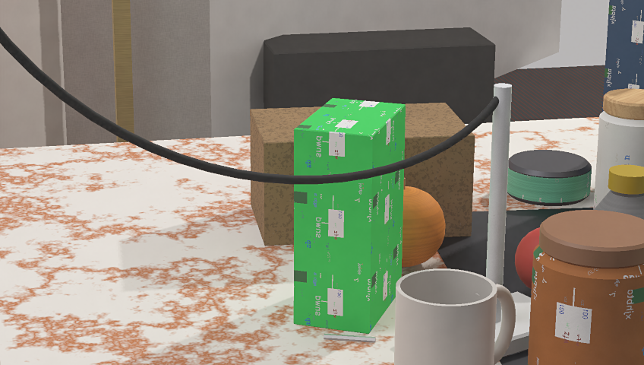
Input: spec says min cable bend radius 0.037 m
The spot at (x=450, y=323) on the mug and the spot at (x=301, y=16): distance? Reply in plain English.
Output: Roughly 3.78 m.
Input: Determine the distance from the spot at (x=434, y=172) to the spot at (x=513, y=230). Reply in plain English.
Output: 0.103 m
